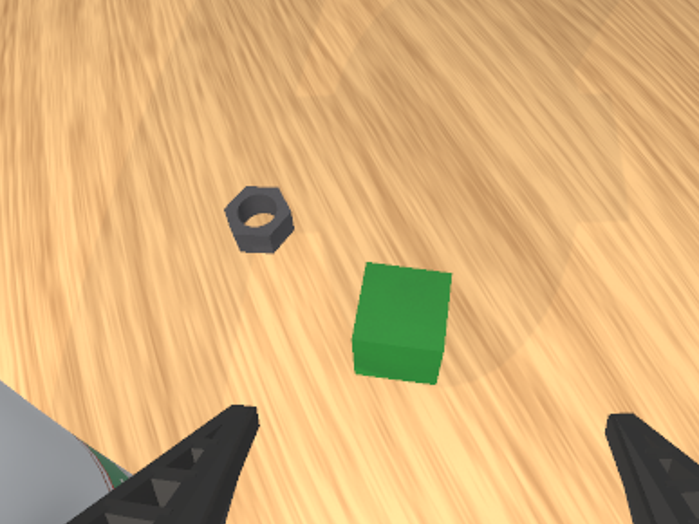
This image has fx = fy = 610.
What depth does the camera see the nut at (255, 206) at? 20cm.
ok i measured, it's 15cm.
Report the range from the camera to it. 15cm.
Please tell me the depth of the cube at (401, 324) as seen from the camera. 11.5cm.
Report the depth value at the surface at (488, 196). 15.3cm.
